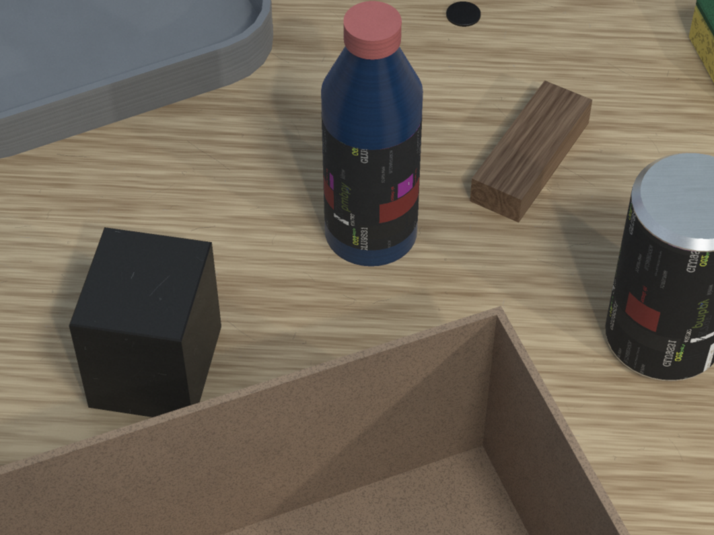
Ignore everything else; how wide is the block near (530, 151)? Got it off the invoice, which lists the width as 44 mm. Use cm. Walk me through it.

True size ≈ 4.4 cm, as given
So the width is 4.4 cm.
